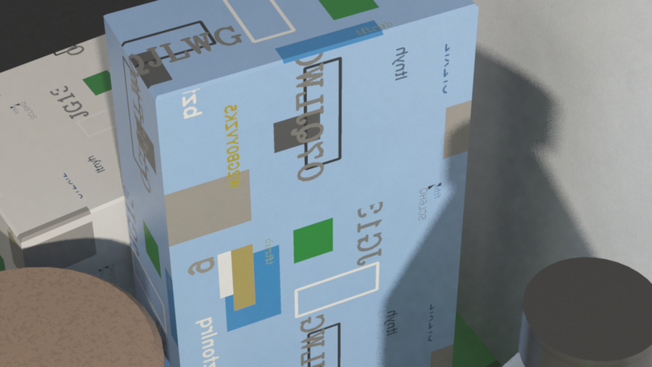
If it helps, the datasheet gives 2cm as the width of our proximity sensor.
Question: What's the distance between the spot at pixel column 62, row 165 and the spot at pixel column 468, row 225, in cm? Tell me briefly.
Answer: Approximately 15cm.

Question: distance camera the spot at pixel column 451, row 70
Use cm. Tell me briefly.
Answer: Somewhere near 43cm.

